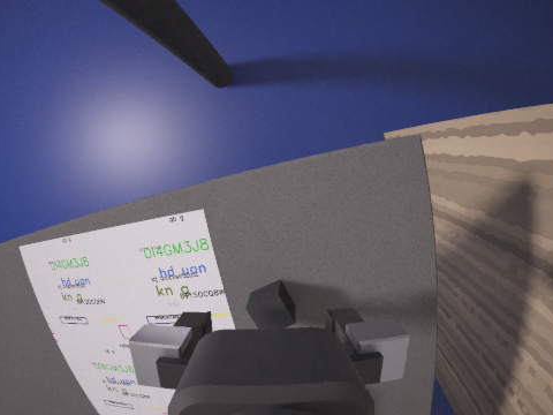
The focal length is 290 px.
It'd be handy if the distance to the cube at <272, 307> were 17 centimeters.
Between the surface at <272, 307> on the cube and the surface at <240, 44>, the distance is 103.4 centimeters.
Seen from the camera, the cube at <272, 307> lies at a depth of 17.5 centimeters.
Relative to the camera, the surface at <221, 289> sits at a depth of 20.1 centimeters.
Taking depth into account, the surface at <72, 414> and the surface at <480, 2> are 175.1 centimeters apart.
